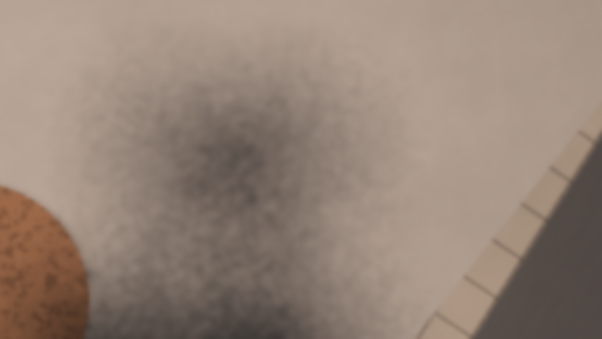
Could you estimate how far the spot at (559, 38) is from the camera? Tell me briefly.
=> About 437 millimeters.
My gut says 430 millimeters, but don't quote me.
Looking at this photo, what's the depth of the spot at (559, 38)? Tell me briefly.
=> 437 millimeters, roughly.
